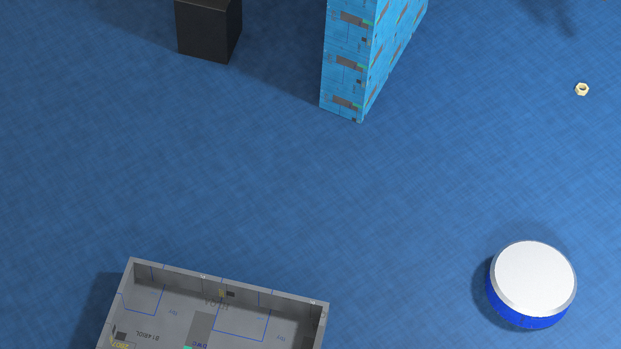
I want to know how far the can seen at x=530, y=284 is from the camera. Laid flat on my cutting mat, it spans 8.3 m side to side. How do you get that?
8.3 m can't be right, so I'll go by the picture.
True size ≈ 8.3 cm
Opposite edges: (490, 264), (570, 304)
Size in the image = √((570 - 490)² + (304 - 264)²) = 89 px
Focal length ≈ 1050 px
Distance = focal length · true size / size in the image = 1050 · 8.3 / 89 = 97.9 cm
